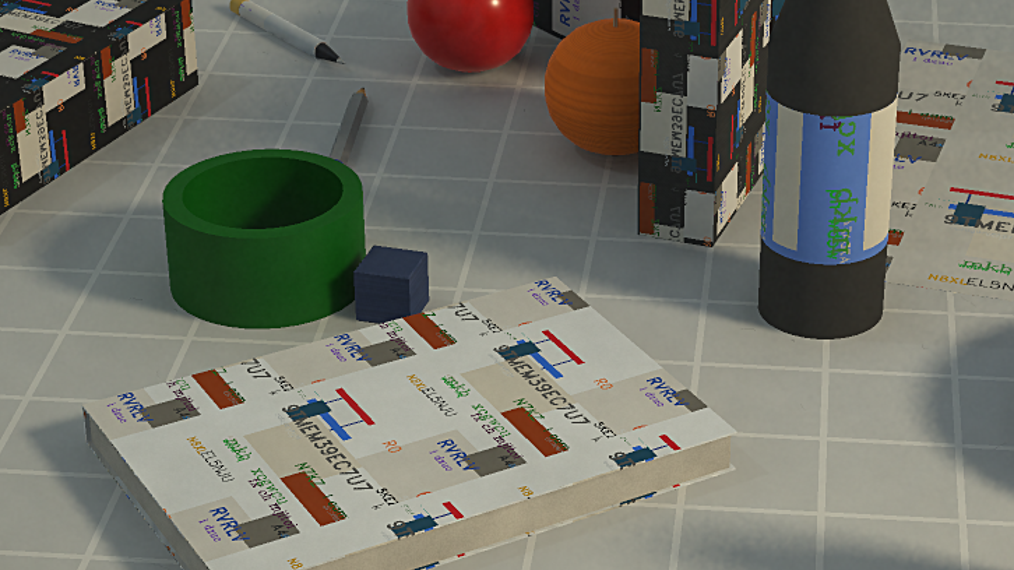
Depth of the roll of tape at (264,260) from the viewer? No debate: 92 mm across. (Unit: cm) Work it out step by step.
Physical span ≈ 9.2 cm (as stated)
Edges: (166, 244), (364, 233)
Span in pixels = √((364 − 166)² + (244 − 233)²) = 198 px
Focal length ≈ 2550 px
Depth = focal length × physical span / span in pixels = 2550 × 9.2 / 198 = 118.5 cm
